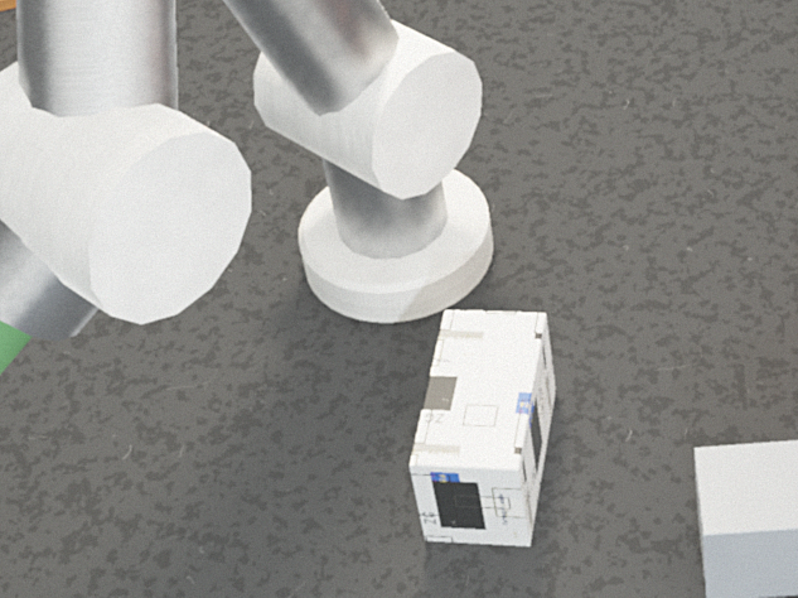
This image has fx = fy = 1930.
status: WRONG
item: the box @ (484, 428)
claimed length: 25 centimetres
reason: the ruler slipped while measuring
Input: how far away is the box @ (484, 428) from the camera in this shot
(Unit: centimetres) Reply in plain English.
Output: 109.1 centimetres, roughly.
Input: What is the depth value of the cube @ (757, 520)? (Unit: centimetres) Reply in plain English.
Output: 103.6 centimetres, roughly.
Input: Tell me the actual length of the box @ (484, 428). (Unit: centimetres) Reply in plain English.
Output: I'd say 13.7 centimetres.
